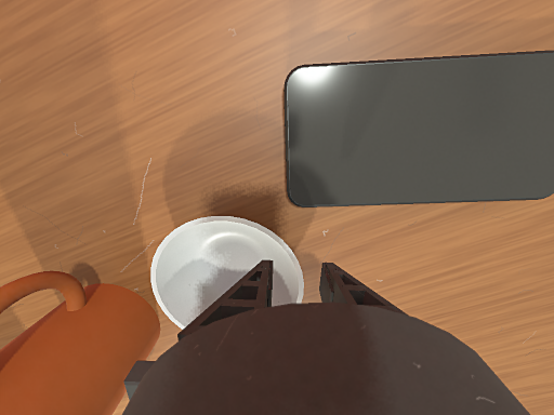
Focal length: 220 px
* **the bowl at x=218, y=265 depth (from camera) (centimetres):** 15.3
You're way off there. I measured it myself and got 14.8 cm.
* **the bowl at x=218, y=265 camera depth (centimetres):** 14.8
